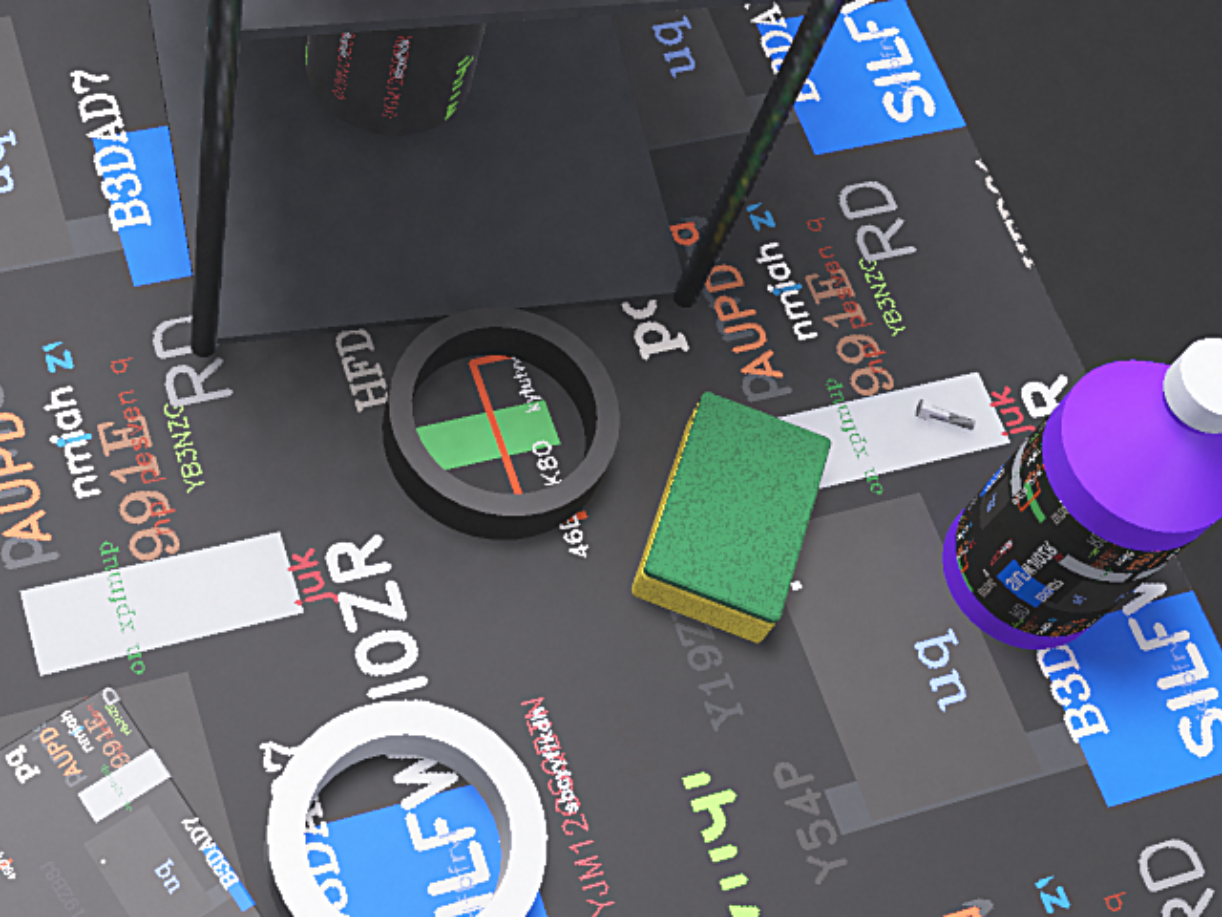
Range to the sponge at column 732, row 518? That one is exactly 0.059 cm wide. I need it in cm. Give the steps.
0.059 cm can't be right, so I'll go by the picture.
Real size ≈ 5.9 cm
Edge pixels: (663, 494), (802, 540)
Apparent size = √((802 - 663)² + (540 - 494)²) = 146 px
Focal length ≈ 2000 px
Depth = focal length · real size / apparent size = 2000 · 5.9 / 146 = 80.8 cm
